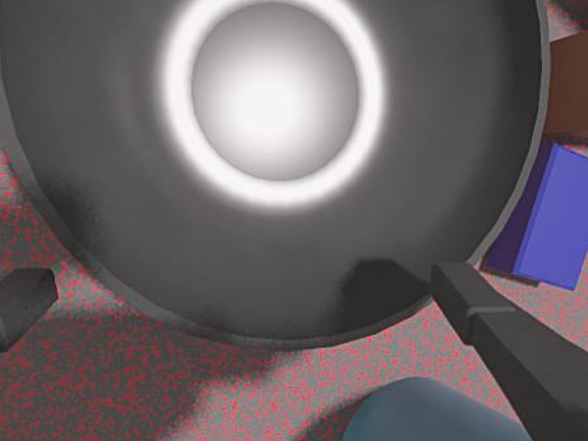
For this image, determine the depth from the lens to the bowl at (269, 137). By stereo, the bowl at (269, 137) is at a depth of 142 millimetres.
142 millimetres
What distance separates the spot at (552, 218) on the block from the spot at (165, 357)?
approx. 152 millimetres
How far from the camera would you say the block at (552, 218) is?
approx. 166 millimetres
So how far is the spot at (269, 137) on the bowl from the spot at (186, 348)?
approx. 78 millimetres
